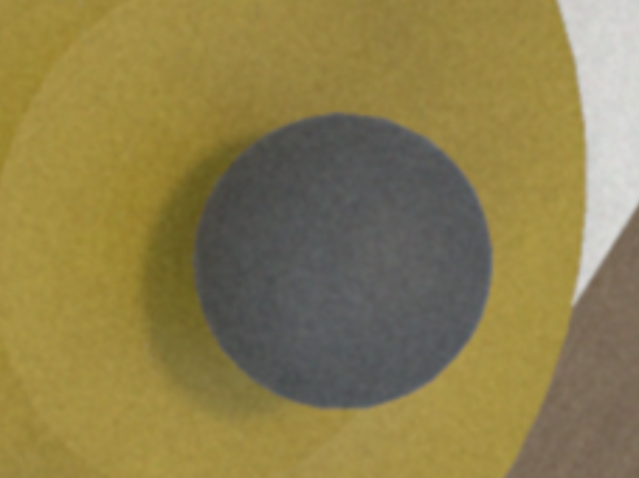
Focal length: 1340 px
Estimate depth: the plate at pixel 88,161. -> Approximately 27.5 cm.
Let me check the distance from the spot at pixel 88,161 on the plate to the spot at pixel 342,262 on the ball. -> Approximately 6.1 cm.
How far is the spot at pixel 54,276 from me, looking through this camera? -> Approximately 27.3 cm.
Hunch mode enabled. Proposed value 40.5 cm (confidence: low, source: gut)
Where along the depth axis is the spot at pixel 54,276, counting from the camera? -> Approximately 27.3 cm.
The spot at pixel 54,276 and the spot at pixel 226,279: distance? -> Approximately 3.9 cm.
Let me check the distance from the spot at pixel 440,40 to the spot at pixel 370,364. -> Approximately 9.8 cm.
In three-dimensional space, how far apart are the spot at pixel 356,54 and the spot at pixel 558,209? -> Approximately 7.2 cm.
